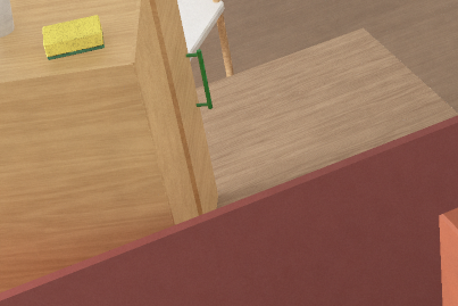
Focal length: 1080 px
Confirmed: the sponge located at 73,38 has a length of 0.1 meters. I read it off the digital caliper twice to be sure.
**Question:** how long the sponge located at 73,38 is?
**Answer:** 0.1 meters

